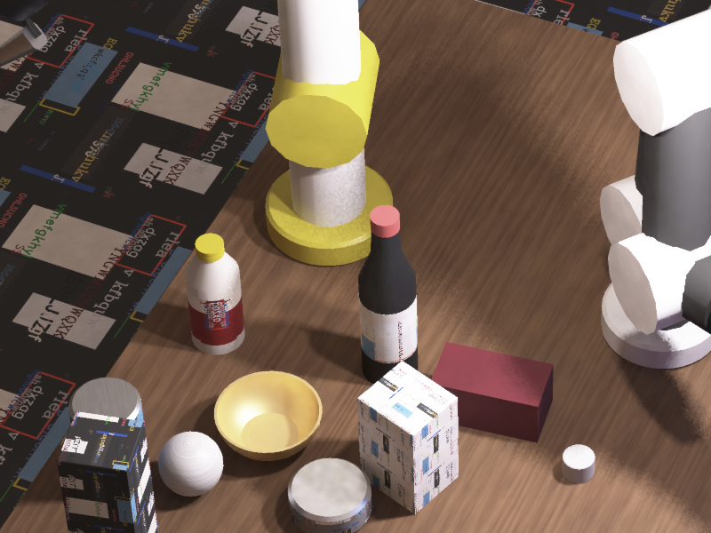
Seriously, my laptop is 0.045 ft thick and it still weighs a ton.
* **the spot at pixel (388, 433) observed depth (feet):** 9.9
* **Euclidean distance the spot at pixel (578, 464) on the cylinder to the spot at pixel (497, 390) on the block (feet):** 0.4
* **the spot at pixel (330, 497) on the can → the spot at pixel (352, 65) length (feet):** 1.5
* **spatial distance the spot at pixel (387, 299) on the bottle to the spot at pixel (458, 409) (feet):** 0.5
